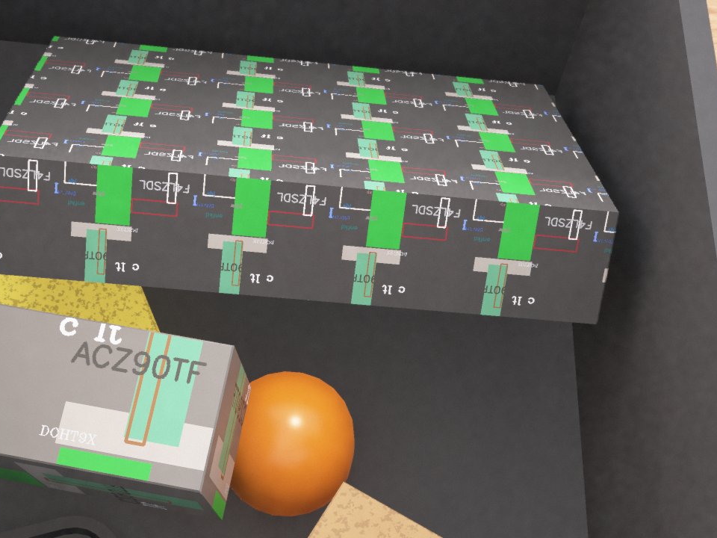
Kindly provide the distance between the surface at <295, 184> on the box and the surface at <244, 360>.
Roughly 16.3 cm.
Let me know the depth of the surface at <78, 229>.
Roughly 65.4 cm.
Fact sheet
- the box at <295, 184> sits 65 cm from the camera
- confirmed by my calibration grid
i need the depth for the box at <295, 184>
65 cm.
